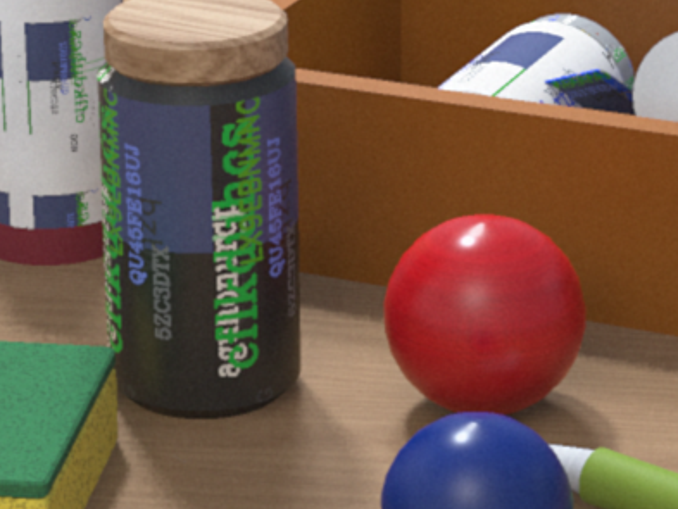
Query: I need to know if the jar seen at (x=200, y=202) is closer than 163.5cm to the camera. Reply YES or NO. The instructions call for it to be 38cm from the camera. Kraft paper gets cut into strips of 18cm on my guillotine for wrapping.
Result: YES.
